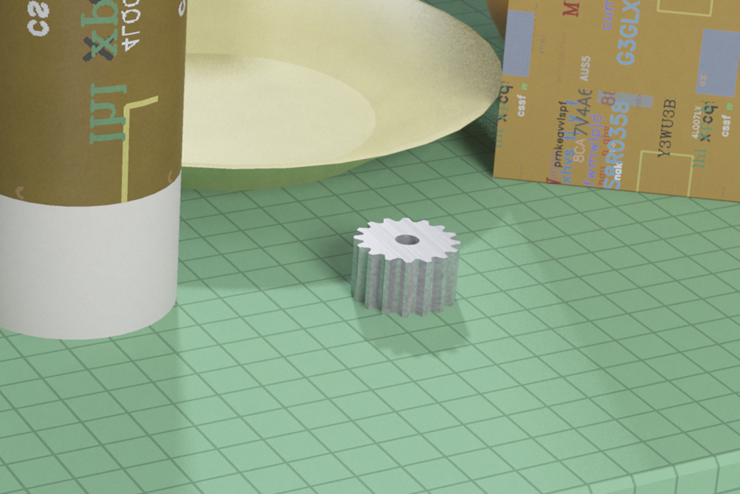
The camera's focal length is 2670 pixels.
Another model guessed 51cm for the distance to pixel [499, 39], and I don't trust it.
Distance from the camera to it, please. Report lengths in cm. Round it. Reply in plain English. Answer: I'd say 97cm.
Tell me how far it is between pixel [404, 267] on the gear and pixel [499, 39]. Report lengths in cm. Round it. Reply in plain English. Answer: Looks like 24cm.
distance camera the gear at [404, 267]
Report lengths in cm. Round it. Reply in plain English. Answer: Roughly 75cm from the viewpoint.
